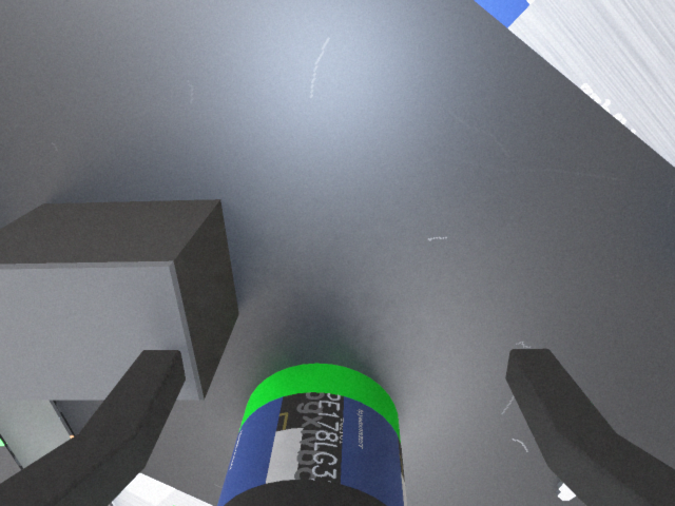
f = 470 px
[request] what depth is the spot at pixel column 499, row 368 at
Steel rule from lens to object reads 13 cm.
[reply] 13 cm
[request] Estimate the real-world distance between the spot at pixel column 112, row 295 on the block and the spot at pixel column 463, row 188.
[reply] Roughly 7.7 cm
